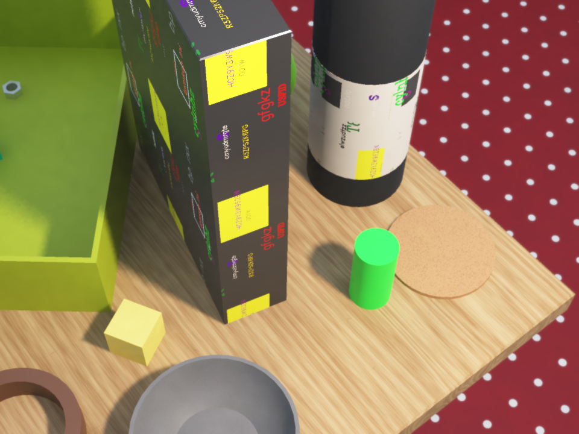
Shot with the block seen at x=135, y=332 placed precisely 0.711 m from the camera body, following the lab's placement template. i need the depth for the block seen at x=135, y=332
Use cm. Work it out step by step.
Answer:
Distance from the camera = 71.1 cm, as given
Answer: 71.1 cm
